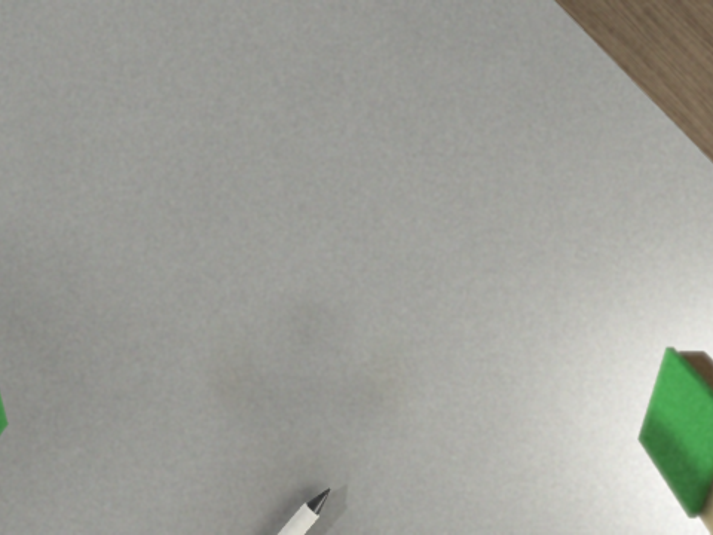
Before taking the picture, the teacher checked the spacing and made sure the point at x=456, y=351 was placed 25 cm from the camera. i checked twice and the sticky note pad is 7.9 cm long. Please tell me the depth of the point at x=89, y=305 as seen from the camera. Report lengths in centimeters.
24.1
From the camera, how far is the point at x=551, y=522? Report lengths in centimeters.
24.7
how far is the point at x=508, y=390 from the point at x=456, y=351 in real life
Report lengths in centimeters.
2.6
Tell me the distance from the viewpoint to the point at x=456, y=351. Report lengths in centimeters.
25
